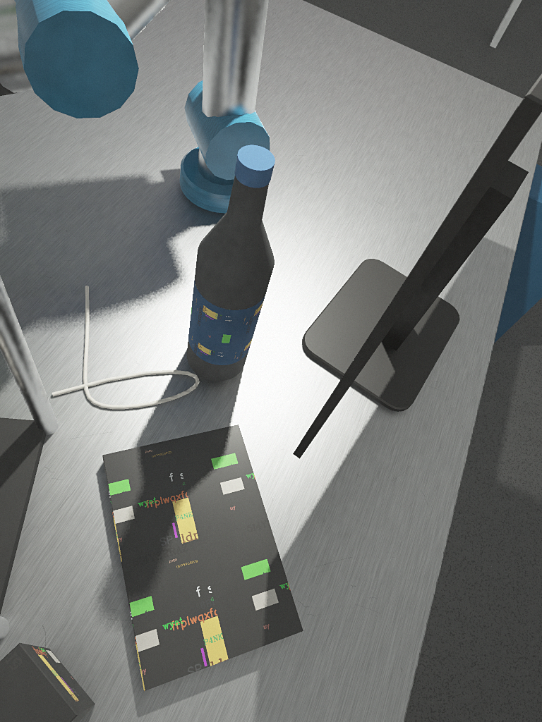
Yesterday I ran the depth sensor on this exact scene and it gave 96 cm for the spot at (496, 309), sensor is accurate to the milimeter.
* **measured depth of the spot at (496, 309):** 96 cm
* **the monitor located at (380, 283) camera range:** 92 cm
